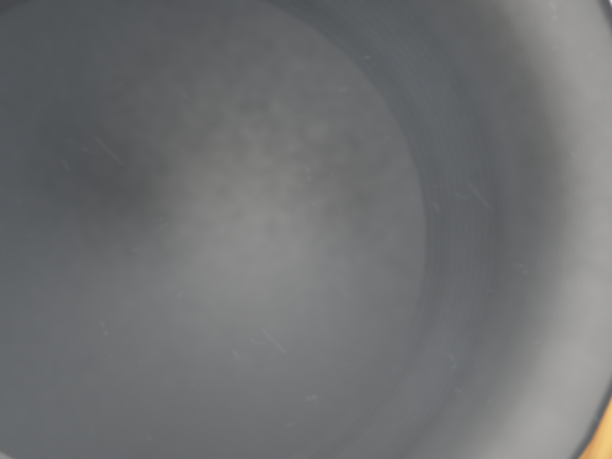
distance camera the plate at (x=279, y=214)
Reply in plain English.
Measured from the camera, the plate at (x=279, y=214) is 179 millimeters away.
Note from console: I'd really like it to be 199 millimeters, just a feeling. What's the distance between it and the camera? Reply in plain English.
The distance from the camera to the plate at (x=279, y=214) is 179 millimeters.
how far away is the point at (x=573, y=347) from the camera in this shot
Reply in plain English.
The scene depth at the point at (x=573, y=347) is 183 millimeters.
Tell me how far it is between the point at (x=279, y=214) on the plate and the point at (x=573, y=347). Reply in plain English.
In the real scene, the point at (x=279, y=214) on the plate and the point at (x=573, y=347) are separated by 79 millimeters, point to point.
